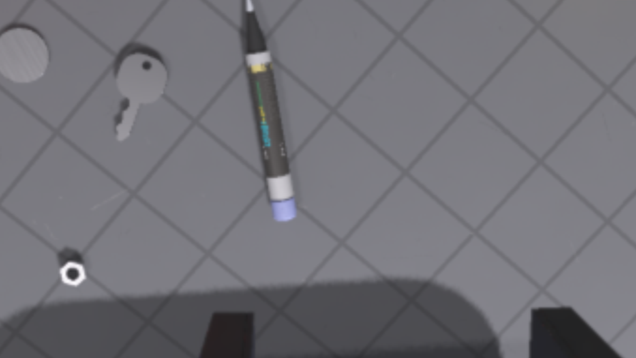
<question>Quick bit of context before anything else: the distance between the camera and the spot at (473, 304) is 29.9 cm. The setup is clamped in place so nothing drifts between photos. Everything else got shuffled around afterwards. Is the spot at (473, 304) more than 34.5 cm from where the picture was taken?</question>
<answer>no</answer>
